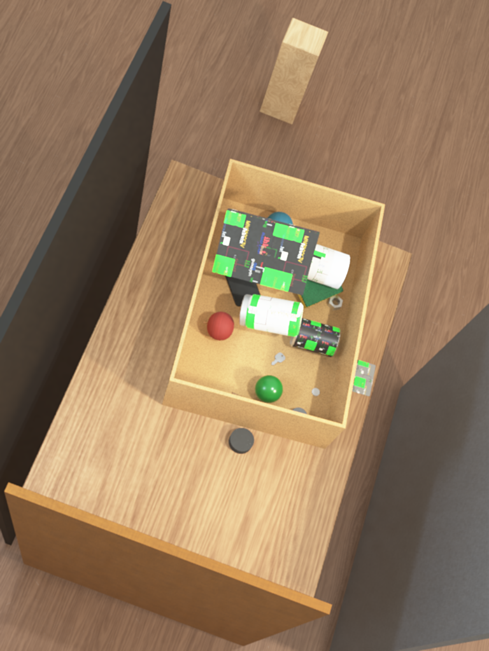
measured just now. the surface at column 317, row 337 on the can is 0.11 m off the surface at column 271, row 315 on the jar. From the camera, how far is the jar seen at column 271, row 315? approximately 1.61 m
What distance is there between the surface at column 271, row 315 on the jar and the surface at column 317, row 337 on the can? 0.11 m
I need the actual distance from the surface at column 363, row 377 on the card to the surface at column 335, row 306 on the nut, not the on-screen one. approximately 0.15 m
